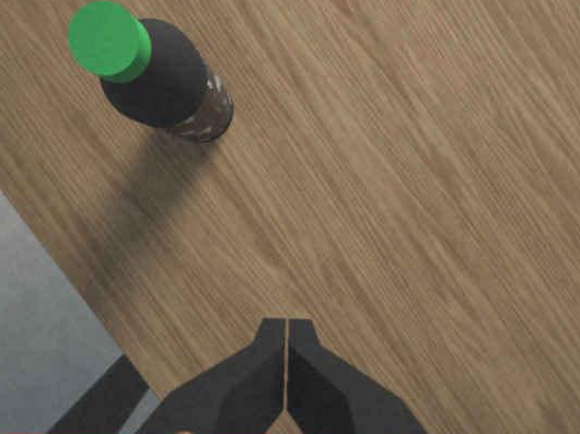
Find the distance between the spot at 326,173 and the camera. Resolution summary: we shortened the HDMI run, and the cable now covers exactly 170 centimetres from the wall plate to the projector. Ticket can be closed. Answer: 33.3 centimetres
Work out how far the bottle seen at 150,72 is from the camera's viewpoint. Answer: 18.2 centimetres
